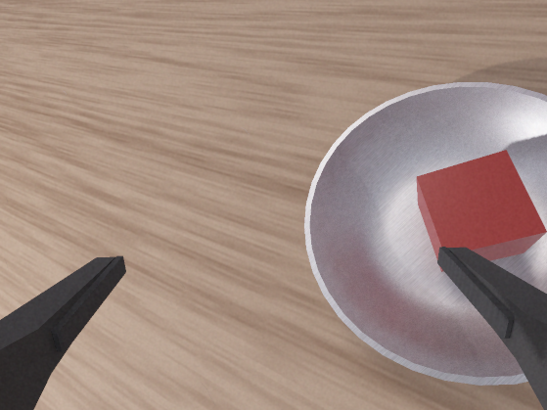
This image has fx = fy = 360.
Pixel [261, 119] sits 27 cm from the camera.
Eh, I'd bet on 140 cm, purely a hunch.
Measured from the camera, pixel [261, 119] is 27 cm away.
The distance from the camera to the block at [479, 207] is 15 cm.
